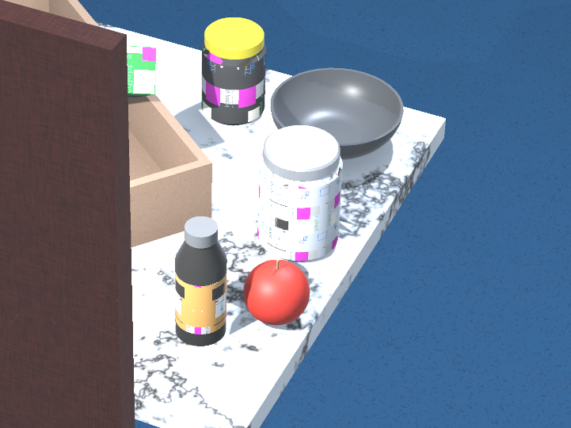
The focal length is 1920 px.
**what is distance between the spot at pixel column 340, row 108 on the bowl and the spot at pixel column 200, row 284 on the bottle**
40 centimeters

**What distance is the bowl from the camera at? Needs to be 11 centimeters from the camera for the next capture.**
208 centimeters

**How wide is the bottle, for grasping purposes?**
5 centimeters

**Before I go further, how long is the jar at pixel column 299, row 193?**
13 centimeters

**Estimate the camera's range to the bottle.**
174 centimeters

